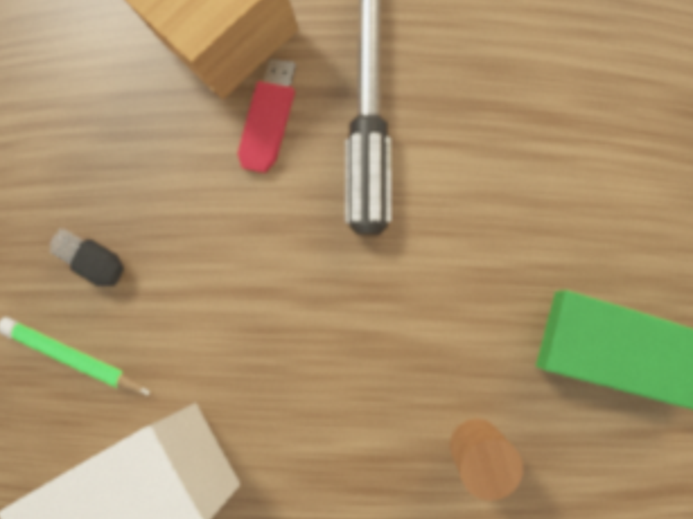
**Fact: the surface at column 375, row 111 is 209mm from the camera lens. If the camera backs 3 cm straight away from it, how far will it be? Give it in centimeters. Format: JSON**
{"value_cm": 23.9}

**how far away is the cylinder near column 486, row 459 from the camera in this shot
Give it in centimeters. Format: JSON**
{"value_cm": 17.2}

